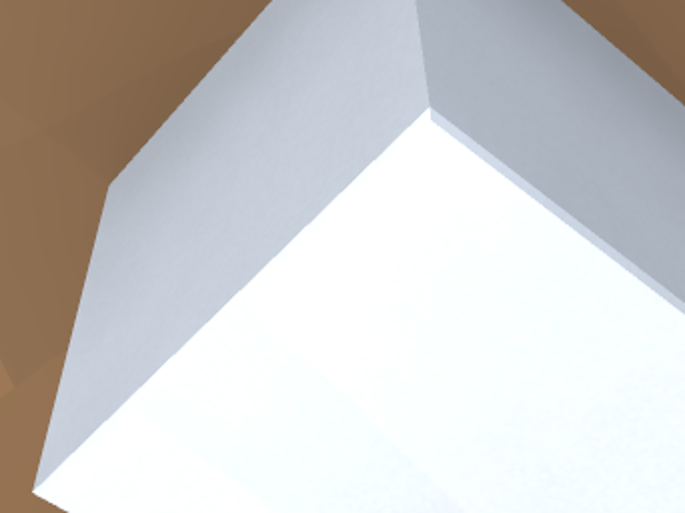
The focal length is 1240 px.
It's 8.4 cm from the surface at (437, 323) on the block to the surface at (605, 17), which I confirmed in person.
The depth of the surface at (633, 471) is 16.1 cm.
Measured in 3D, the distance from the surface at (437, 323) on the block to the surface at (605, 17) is 8.4 cm.
